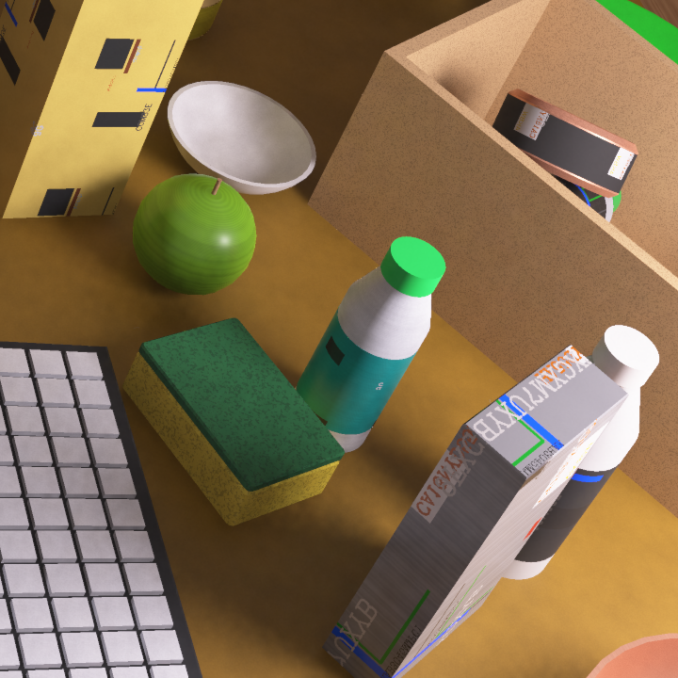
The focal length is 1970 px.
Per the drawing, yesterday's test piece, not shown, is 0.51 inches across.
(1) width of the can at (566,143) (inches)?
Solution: 1.4 inches.
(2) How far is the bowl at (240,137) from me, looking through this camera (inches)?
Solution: 47.2 inches.
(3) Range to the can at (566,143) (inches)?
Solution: 44.3 inches.
